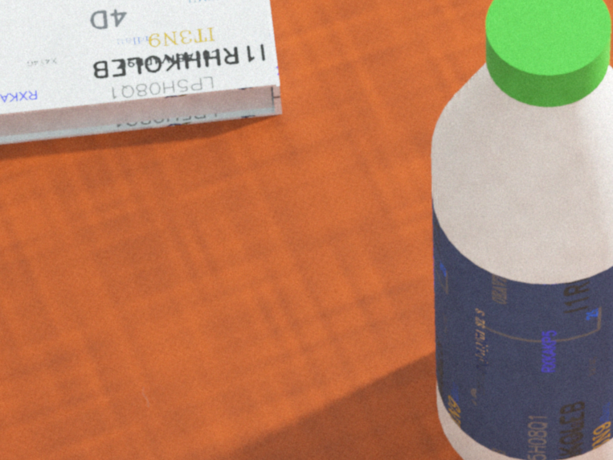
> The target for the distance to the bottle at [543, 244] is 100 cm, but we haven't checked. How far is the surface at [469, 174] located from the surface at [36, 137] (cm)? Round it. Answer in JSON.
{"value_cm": 21}
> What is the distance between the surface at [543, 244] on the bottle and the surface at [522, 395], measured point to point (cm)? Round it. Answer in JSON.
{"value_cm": 7}
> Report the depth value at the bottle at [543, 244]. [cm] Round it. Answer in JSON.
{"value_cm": 90}
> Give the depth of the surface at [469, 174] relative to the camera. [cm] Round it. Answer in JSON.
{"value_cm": 90}
